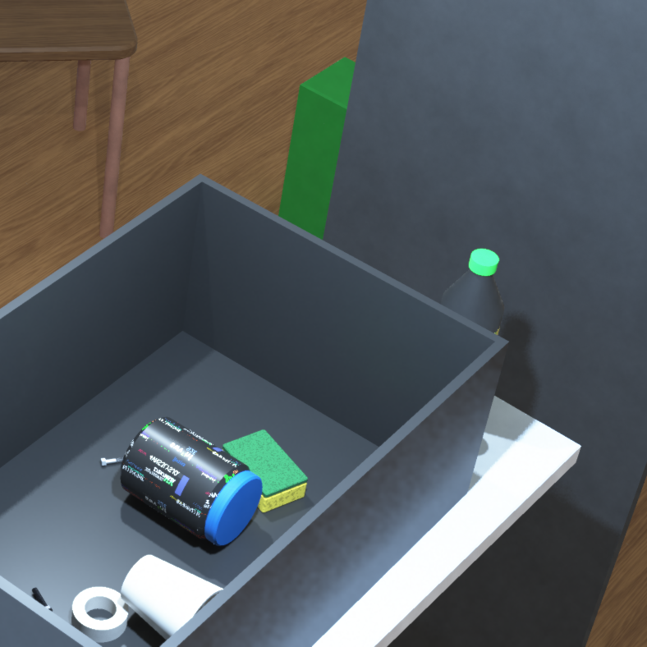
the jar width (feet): 0.3
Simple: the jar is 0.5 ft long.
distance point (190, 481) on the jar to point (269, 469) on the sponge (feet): 0.4
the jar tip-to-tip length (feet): 0.5
